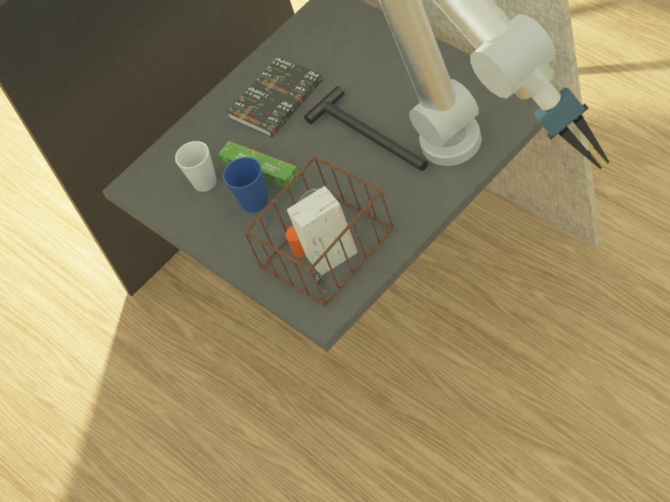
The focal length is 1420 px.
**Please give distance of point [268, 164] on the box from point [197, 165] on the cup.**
16 cm or so.

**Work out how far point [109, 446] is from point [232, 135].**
Roughly 90 cm.

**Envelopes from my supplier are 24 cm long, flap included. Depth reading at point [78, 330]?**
Looks like 390 cm.

